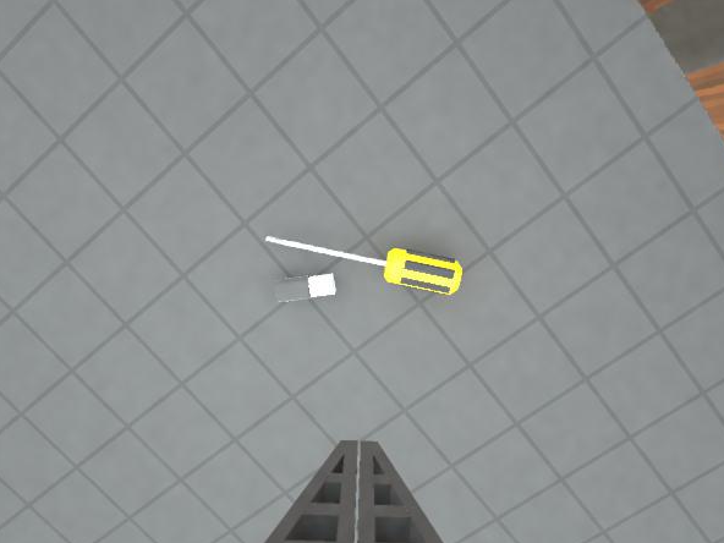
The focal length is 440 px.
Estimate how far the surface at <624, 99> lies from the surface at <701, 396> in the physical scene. 19.9 cm.
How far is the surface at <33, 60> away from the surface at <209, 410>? 24.2 cm.
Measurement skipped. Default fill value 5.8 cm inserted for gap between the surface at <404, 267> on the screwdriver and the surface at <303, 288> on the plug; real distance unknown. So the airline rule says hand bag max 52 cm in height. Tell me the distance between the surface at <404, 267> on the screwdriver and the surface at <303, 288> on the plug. 6.3 cm.
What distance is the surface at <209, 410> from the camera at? 30.4 cm.
